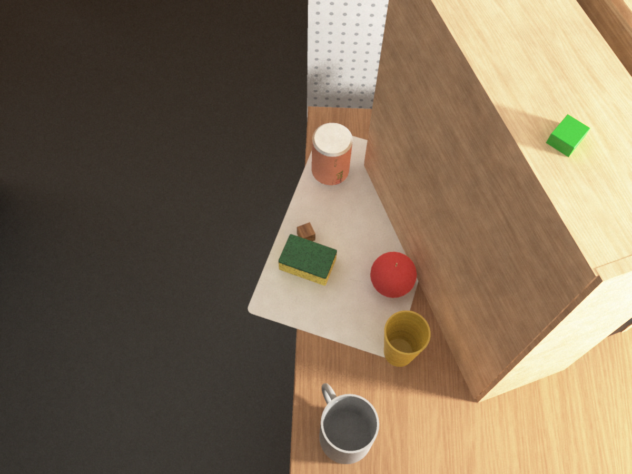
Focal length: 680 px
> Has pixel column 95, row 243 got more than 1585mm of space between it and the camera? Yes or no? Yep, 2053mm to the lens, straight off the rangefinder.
yes
